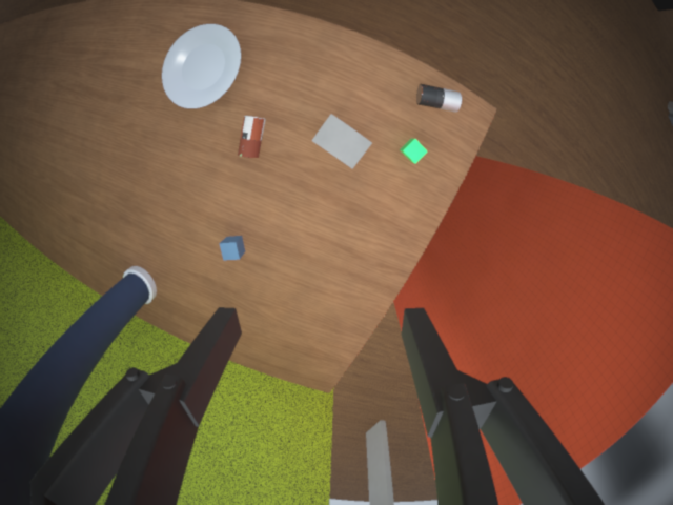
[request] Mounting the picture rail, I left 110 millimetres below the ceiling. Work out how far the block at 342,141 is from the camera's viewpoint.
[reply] 347 millimetres
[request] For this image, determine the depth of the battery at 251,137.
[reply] 352 millimetres
